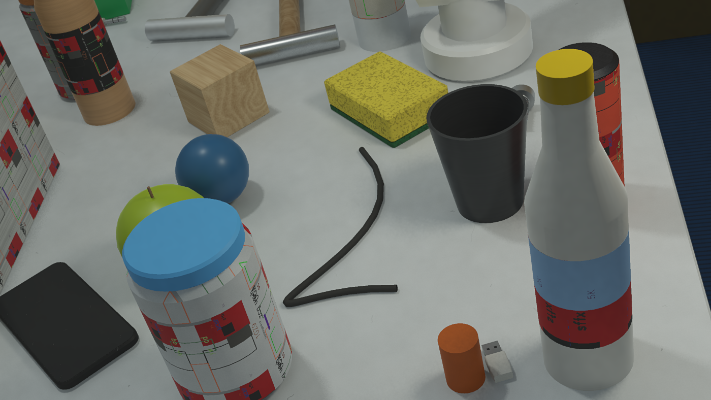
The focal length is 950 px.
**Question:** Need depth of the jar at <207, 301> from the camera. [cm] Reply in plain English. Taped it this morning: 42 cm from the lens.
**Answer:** No need to estimate: it's 42 cm.

